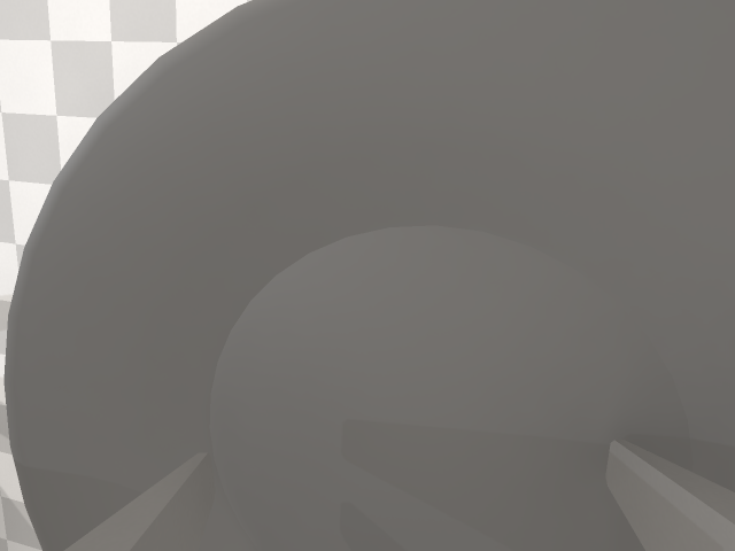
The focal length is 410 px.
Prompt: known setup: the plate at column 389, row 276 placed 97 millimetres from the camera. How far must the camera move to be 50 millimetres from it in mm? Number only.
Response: 47

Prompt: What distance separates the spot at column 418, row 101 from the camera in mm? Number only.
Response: 78

